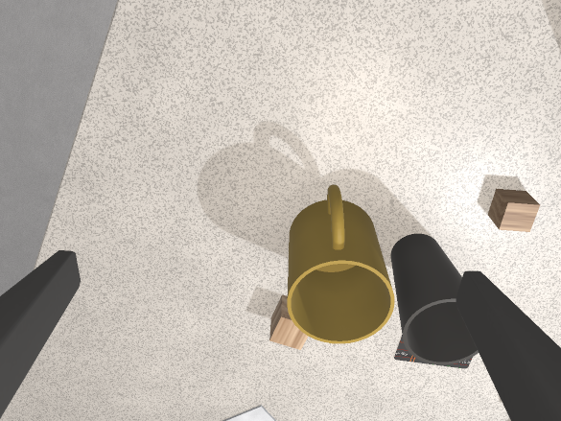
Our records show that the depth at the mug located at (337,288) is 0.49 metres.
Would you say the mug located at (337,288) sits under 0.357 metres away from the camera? No
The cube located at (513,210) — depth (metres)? 0.442
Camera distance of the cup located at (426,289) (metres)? 0.402
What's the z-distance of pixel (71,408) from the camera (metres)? 0.65
